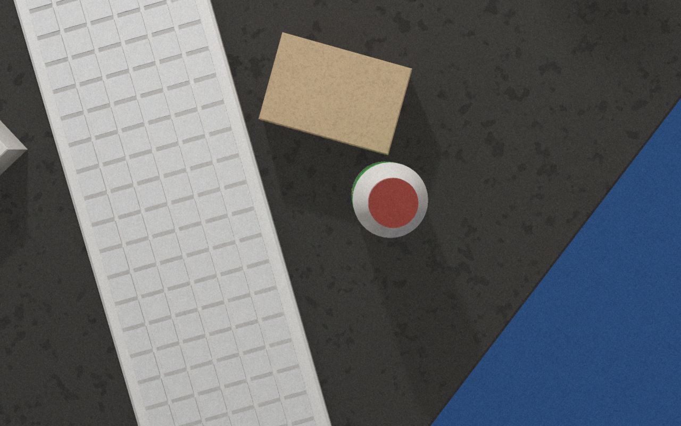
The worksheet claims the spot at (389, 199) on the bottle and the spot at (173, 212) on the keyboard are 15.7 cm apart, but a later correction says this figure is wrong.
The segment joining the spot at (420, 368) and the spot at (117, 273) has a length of 22.3 cm.
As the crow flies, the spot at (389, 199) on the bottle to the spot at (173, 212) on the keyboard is 18.6 cm.
